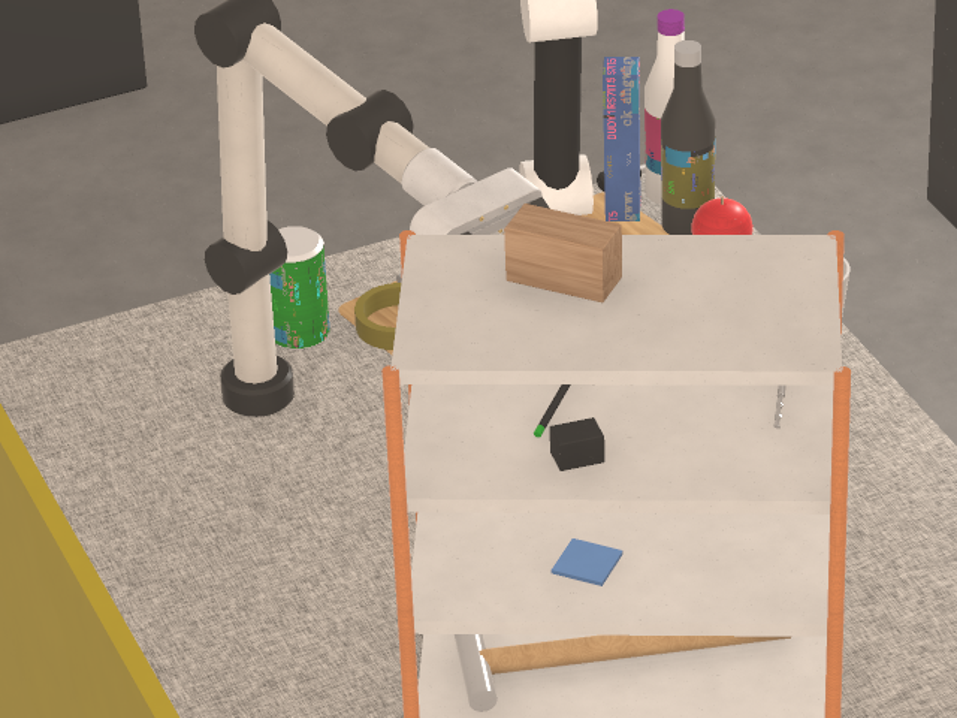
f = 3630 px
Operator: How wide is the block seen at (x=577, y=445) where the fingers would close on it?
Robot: 0.05 m
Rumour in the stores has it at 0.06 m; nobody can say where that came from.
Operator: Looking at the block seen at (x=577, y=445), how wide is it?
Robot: 0.05 m
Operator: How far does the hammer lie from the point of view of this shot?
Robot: 3.44 m
